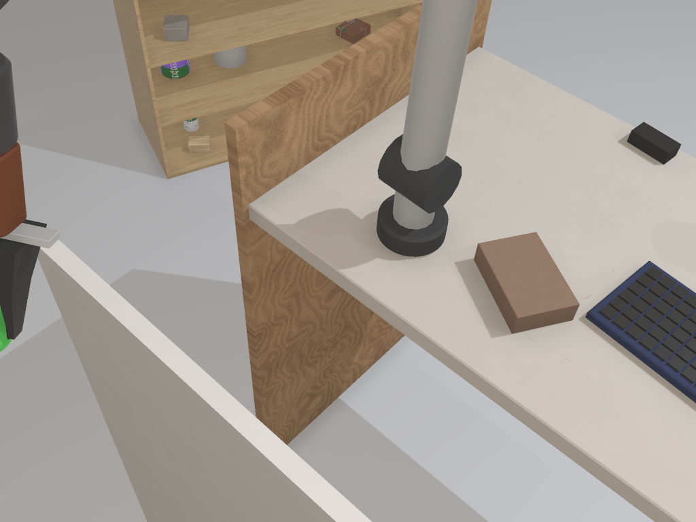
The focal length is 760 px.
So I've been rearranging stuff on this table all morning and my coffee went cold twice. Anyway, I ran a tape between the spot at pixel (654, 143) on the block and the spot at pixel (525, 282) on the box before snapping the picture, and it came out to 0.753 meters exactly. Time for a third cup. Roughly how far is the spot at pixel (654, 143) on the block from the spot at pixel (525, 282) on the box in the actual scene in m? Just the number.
0.753
